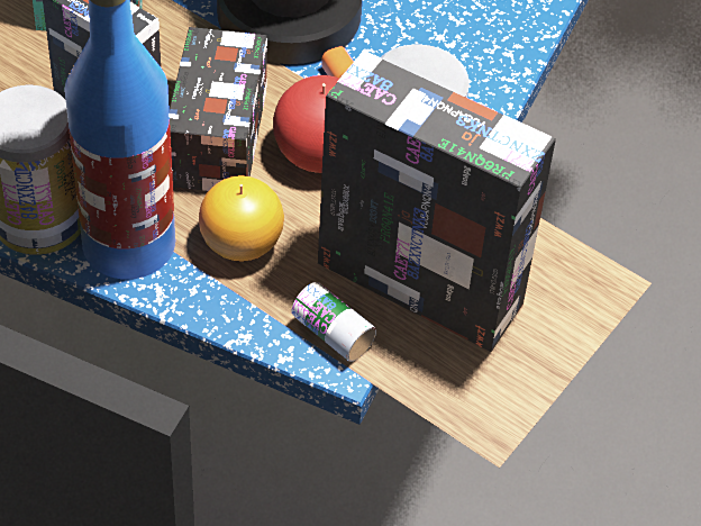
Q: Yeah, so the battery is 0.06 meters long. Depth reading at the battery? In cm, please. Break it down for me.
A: Actual span = 6.0 cm, as given
Edge pixels: (300, 294), (367, 348)
Span in pixels = √((367 - 300)² + (348 - 294)²) = 86 px
Focal length ≈ 1790 px
Depth = focal length · actual span / span in pixels = 1790 · 6.0 / 86 = 124.9 cm
